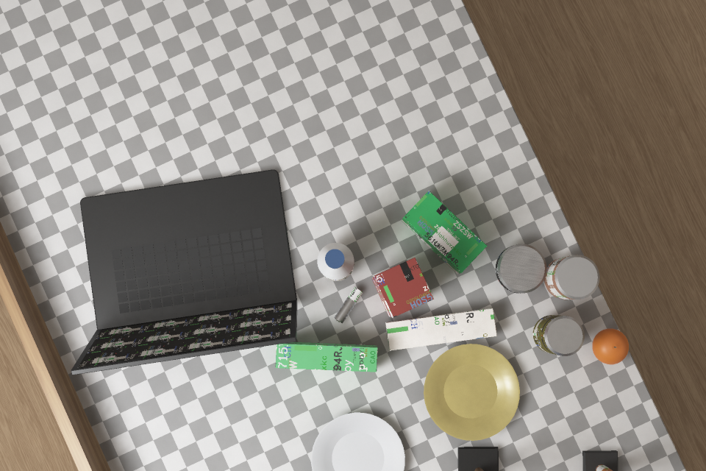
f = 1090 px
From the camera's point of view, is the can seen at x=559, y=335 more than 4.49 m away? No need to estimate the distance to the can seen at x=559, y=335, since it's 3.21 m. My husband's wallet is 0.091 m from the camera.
Nope
